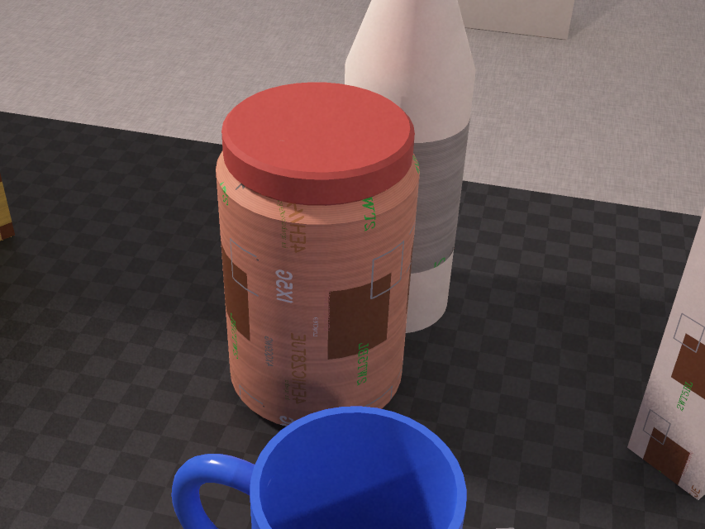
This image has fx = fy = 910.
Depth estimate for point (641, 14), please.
Approximately 3.158 m.
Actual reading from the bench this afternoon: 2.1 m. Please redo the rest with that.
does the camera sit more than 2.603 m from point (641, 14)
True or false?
False.
